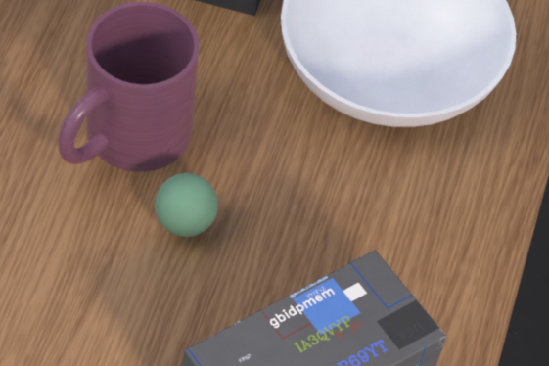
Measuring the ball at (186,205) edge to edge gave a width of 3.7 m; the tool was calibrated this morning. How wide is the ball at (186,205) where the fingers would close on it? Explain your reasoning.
3.7 m can't be right, so I'll go by the picture.
Depth ≈ 96.5 cm
Edges: (164, 227), (208, 183)
Span in the image = √((208 − 164)² + (227 − 183)²) = 62 px
Focal length ≈ 1600 px
Actual span = depth × span in the image / focal length = 96.5 × 62 / 1600 = 3.7 cm
